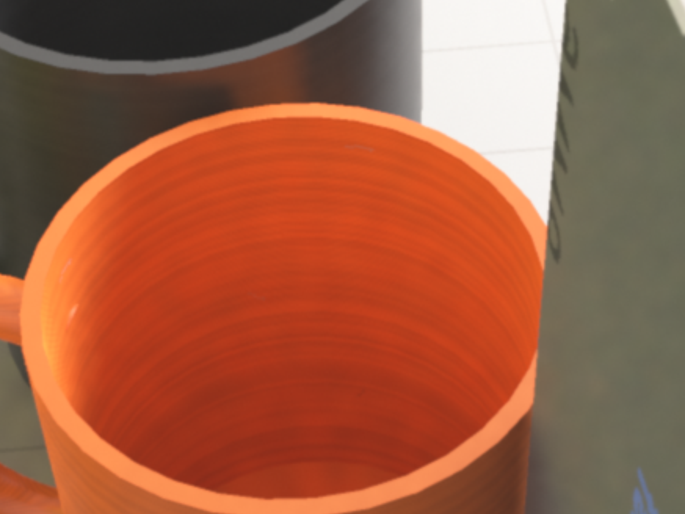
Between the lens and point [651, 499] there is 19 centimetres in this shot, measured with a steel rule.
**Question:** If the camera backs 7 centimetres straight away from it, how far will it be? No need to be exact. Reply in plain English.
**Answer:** That comes to 26 centimetres.

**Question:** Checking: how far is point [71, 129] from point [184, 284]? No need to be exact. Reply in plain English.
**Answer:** It comes to 3 centimetres.

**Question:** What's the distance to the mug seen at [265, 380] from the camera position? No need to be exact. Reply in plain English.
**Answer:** That's 34 centimetres.

